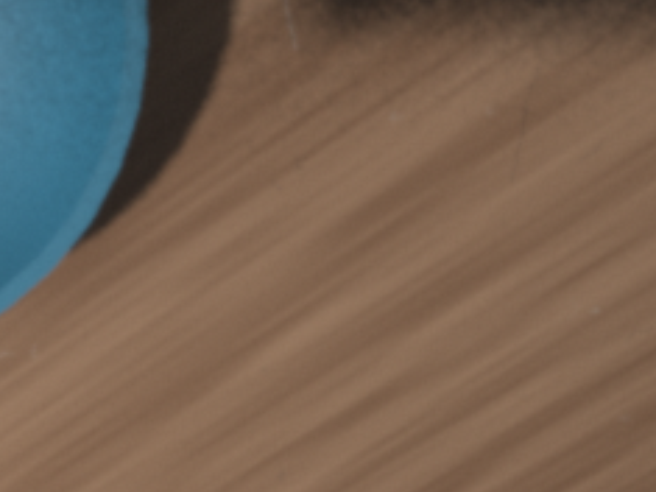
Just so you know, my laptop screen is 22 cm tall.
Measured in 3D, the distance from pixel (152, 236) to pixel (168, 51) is 3.1 cm.
